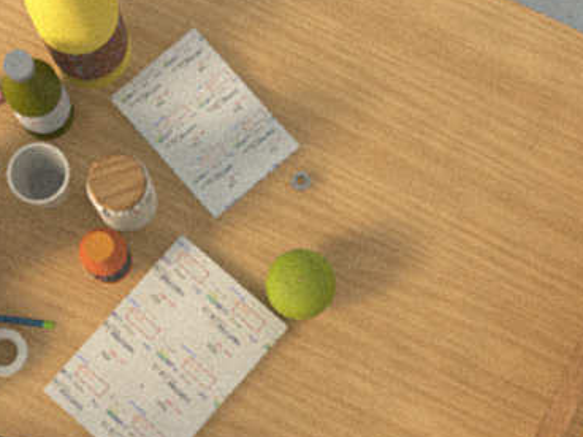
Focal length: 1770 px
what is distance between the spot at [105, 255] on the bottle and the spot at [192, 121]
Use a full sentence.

The distance from the spot at [105, 255] on the bottle to the spot at [192, 121] is 21 cm.

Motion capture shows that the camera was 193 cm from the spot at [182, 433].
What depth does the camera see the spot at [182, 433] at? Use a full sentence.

The camera sees the spot at [182, 433] at a depth of 193 cm.

